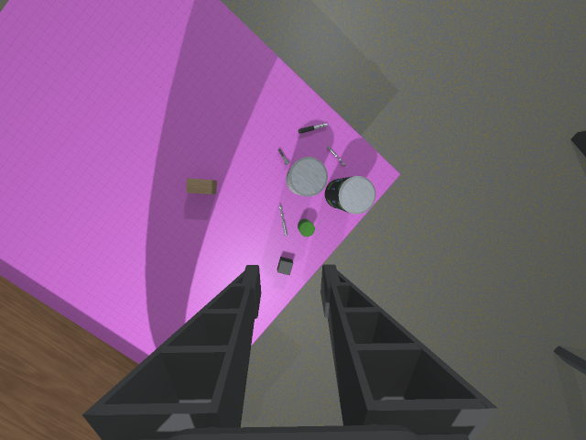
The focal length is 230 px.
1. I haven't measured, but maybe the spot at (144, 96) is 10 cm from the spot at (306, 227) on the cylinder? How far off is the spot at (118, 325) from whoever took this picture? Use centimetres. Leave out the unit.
52.1
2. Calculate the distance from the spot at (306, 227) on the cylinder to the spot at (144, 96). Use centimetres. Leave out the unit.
41.6
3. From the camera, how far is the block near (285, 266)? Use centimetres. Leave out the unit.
50.3
